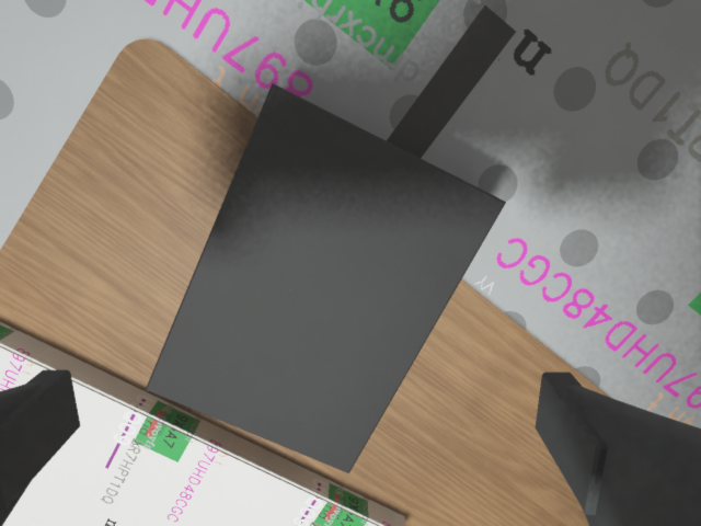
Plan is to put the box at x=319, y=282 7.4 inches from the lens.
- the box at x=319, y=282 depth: 6.9 inches
